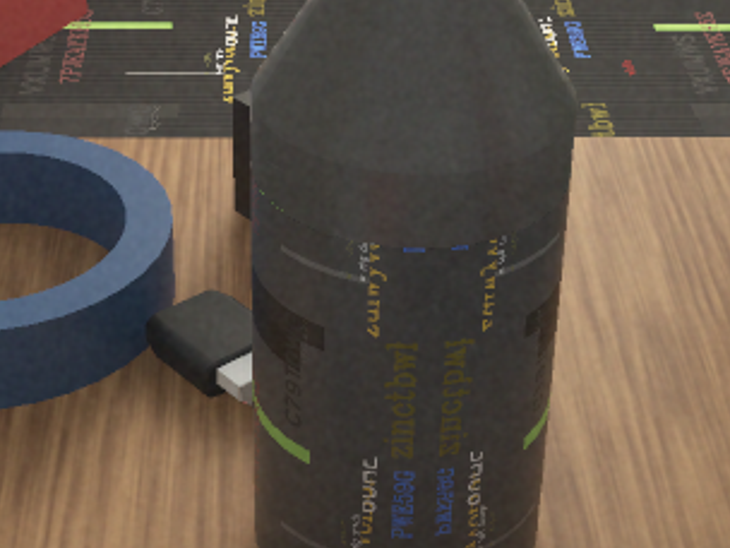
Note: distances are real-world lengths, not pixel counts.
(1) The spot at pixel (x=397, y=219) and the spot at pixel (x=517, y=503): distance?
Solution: ~0.085 m
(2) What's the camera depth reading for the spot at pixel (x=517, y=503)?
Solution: ~0.388 m
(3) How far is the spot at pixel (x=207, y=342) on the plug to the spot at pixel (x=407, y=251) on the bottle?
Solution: ~0.131 m
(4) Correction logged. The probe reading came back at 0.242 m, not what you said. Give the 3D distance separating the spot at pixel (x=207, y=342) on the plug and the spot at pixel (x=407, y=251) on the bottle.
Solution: 0.242 m
